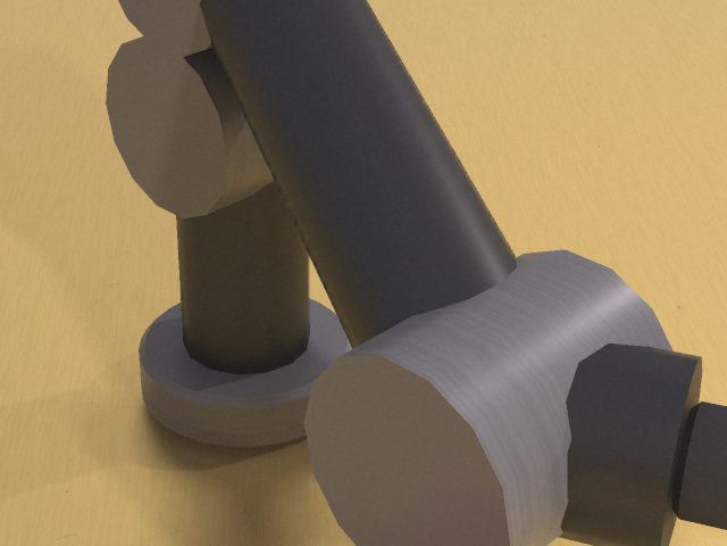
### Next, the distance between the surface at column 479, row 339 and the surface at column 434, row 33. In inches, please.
36.5 inches.

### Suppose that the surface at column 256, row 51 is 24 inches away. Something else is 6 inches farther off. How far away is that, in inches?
30 inches.

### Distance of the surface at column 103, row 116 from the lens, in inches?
46.8 inches.

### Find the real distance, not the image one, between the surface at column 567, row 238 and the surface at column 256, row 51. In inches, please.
18 inches.

